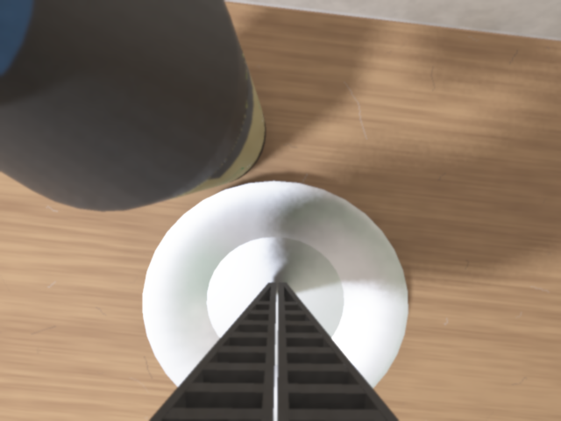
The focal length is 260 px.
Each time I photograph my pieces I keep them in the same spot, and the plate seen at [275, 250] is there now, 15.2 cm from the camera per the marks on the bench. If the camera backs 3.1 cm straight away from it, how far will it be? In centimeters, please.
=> 18.3 cm
